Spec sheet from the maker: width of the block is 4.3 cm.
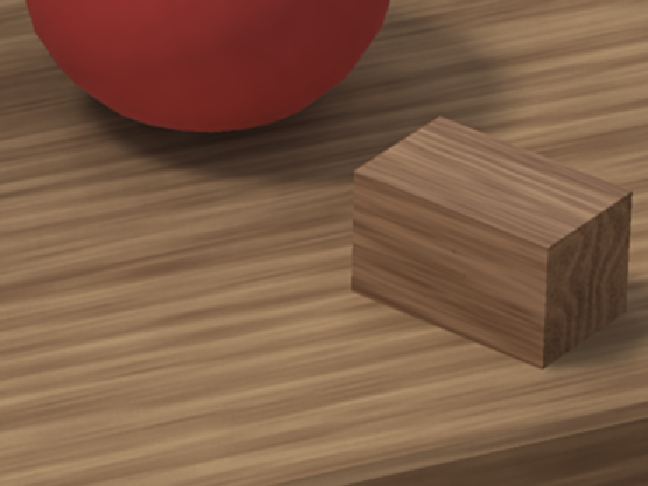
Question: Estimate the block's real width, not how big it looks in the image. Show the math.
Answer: Real size ~ 4.3 cm (given)
So the width is 4.3 cm.
